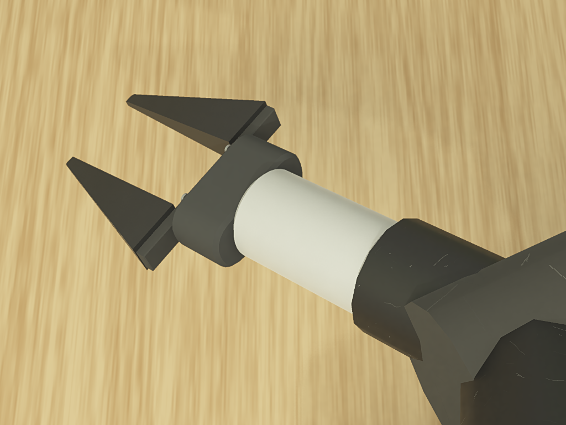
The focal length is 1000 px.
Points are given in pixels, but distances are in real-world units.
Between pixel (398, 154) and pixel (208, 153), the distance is 13 centimeters.
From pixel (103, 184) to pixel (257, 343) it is 17 centimeters.
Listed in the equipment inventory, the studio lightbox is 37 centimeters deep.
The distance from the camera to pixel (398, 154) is 70 centimeters.
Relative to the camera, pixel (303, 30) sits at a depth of 74 centimeters.
